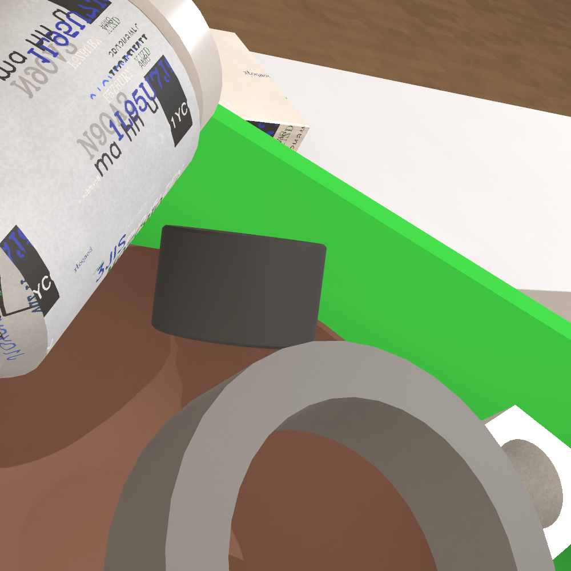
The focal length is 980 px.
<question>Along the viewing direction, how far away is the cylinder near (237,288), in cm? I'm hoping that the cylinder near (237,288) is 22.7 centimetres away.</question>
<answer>26.6 centimetres</answer>
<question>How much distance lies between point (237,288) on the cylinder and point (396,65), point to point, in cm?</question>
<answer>256.2 centimetres</answer>
